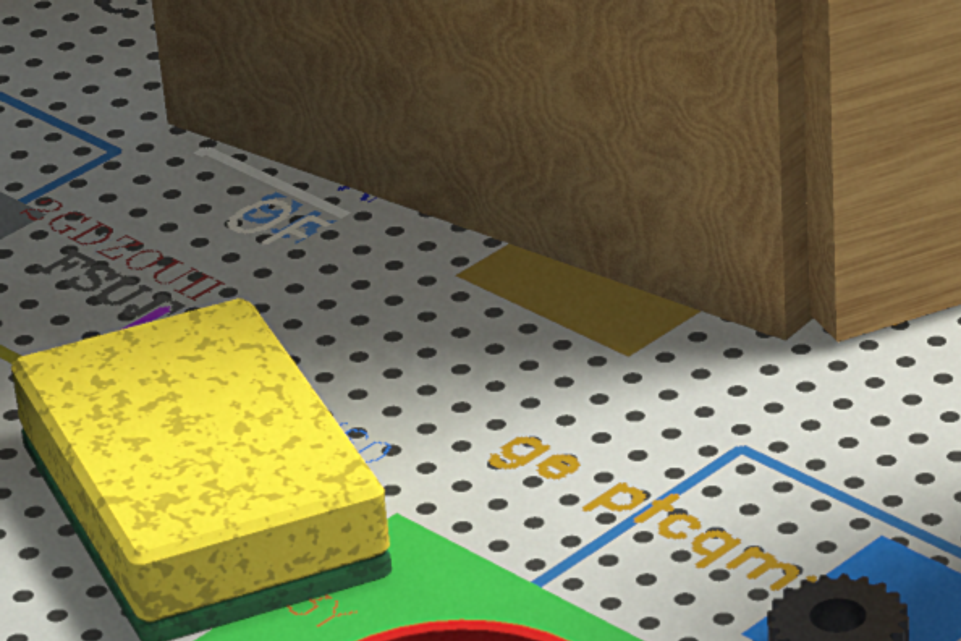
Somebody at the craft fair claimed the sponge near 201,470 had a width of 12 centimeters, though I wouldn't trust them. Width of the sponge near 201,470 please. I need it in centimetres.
6.7
